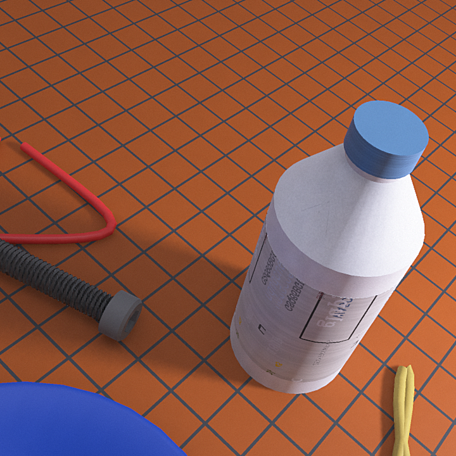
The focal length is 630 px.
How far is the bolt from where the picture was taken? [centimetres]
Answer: Roughly 33.2 centimetres.
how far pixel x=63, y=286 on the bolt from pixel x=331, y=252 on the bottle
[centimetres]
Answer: Roughly 15.9 centimetres.
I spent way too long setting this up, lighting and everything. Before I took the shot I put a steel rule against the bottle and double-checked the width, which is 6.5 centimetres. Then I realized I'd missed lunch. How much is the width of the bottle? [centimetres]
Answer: 6.5 centimetres.
